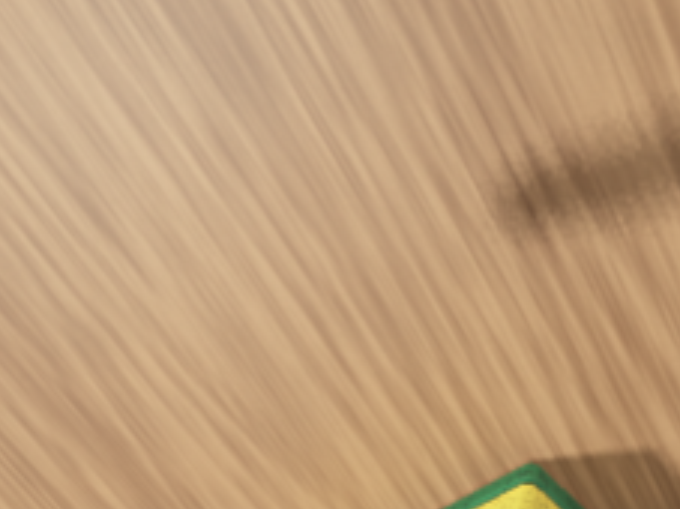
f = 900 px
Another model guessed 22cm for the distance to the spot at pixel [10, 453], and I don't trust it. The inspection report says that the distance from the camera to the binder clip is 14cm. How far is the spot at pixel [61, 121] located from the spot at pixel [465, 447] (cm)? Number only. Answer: 11
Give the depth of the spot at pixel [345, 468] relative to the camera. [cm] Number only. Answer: 21.6
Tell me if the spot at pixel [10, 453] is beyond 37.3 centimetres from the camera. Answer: No
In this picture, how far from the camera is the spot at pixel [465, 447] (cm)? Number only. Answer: 20.2
